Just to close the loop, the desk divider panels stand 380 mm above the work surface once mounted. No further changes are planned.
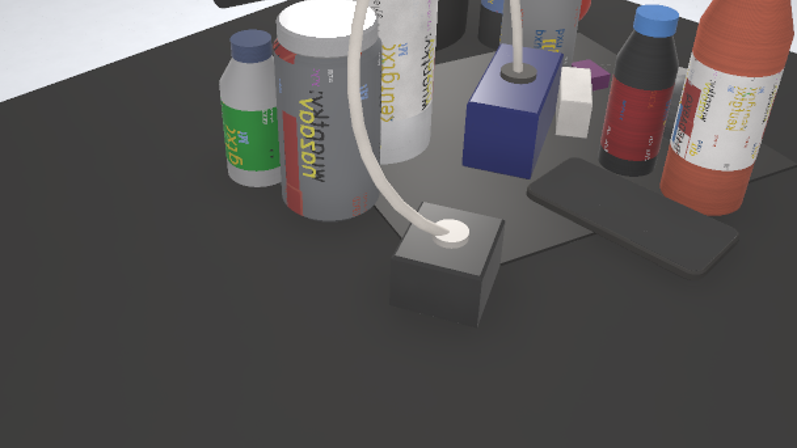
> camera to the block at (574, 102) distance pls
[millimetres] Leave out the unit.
694
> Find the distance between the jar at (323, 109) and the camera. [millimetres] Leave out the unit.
554
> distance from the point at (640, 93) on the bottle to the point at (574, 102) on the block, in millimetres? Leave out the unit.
77
